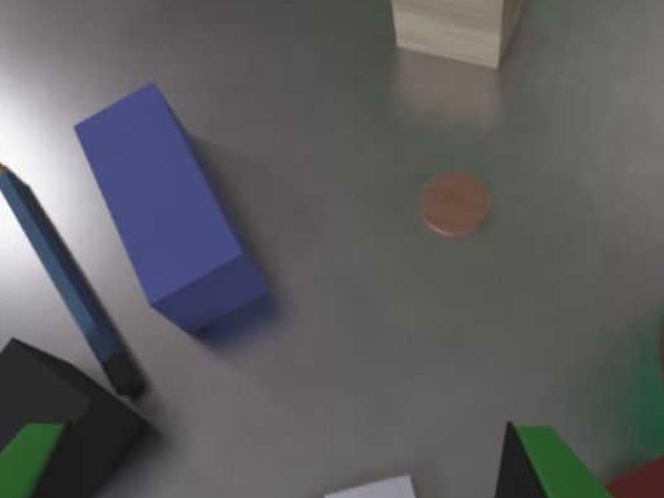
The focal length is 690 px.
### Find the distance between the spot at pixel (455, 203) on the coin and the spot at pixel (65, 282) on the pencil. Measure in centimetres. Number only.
14.6

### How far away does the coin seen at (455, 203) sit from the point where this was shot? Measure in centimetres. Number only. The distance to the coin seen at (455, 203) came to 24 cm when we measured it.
24

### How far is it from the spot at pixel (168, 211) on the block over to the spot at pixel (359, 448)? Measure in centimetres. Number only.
9.7

